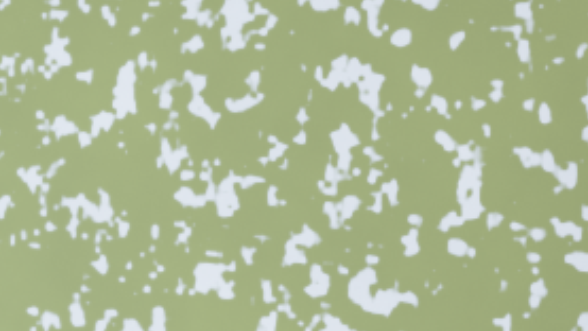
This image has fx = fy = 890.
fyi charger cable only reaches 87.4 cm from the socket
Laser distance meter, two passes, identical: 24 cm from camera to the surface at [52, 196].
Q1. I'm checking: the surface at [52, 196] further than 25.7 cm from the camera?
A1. no

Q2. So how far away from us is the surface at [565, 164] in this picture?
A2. 19.8 cm

